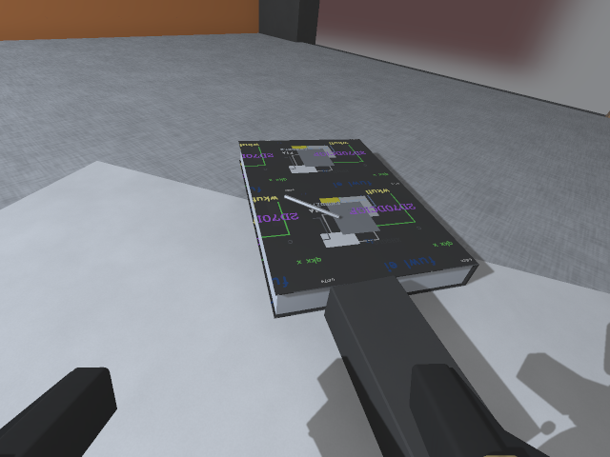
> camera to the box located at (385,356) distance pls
around 14.2 cm
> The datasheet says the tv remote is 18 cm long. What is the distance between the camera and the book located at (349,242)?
around 21.2 cm
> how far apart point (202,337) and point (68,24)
around 94.2 cm
